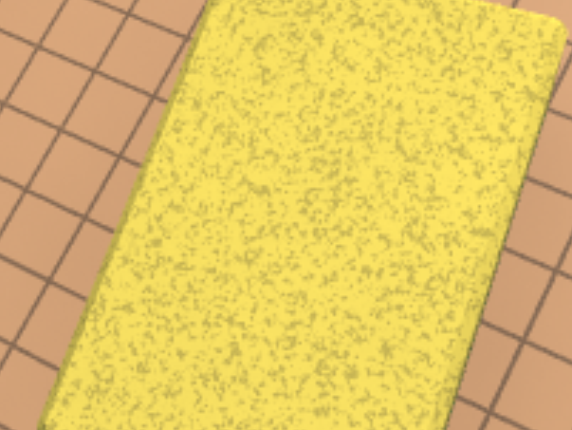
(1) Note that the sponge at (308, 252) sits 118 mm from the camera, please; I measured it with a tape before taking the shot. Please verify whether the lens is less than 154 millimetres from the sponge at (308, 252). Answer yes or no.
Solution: yes
